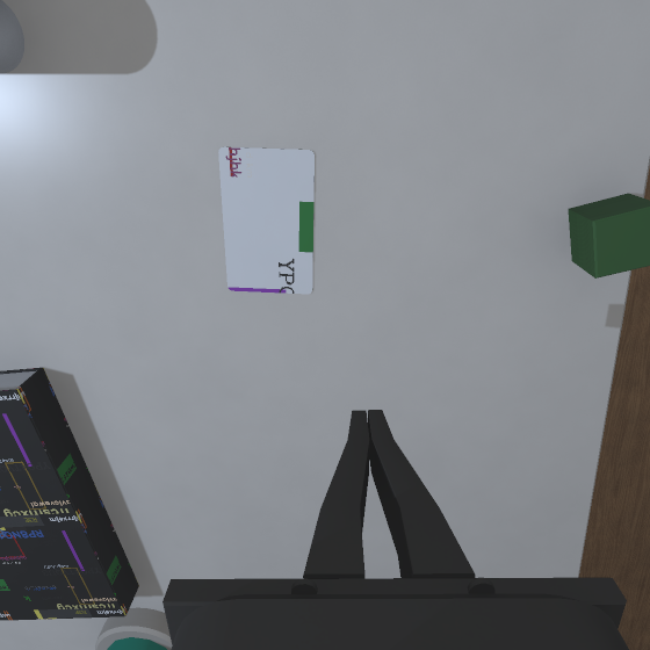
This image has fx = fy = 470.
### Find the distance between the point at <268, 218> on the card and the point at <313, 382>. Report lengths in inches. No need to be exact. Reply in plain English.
5 inches or so.

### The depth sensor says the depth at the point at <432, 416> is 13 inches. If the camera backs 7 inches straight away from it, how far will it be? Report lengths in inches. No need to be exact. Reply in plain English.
Going by the figure you gave, it's 20 inches.

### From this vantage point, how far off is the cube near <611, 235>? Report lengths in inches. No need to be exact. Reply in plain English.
It's 9 inches away.

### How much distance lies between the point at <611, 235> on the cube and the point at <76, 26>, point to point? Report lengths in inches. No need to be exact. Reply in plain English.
It comes to 11 inches.

